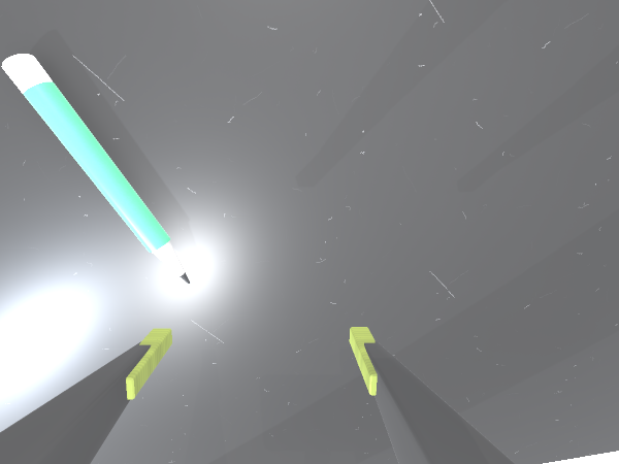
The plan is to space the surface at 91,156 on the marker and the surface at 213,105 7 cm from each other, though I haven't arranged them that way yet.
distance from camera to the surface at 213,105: 15.2 cm
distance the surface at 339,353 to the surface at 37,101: 21.6 cm
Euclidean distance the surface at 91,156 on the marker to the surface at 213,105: 6.2 cm
